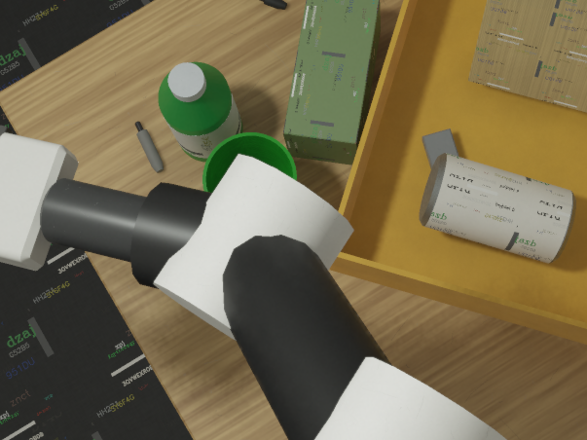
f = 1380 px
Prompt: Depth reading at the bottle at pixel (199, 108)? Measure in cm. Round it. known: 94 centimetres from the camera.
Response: 94 centimetres

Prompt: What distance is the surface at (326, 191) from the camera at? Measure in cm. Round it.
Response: about 102 centimetres

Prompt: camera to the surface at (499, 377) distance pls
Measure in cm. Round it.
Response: about 98 centimetres

